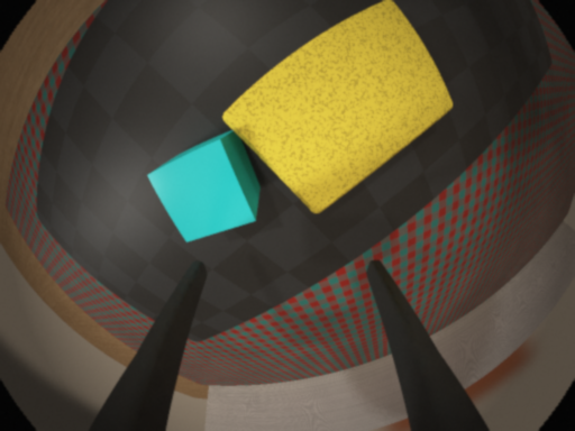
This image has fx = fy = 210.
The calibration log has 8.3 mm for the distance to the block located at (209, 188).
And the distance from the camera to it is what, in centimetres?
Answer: That 8.3 mm doesn't fit this picture. I'd estimate 8.3 cm.
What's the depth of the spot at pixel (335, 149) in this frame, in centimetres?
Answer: 8.8 cm
